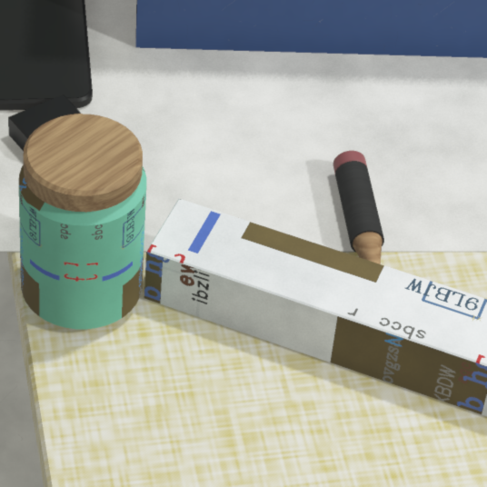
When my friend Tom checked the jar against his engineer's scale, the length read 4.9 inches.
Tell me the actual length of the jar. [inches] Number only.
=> 4.9
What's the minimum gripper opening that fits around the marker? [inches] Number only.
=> 0.8
